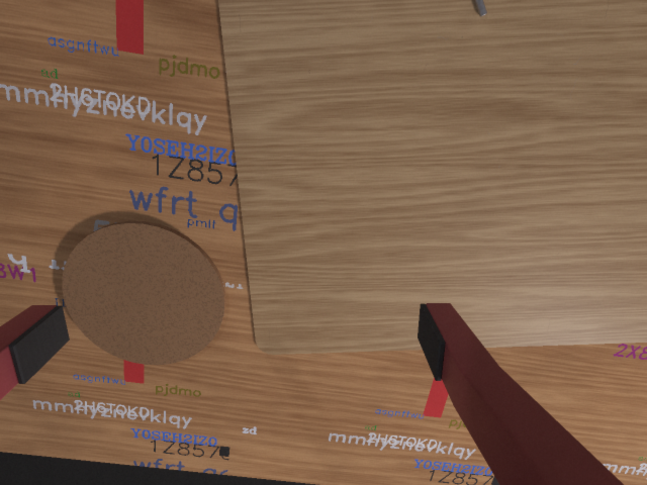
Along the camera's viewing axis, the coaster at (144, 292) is 23.7cm out.
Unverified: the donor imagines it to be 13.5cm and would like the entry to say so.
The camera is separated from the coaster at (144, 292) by 23.7cm.
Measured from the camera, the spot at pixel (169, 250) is 22.7cm away.
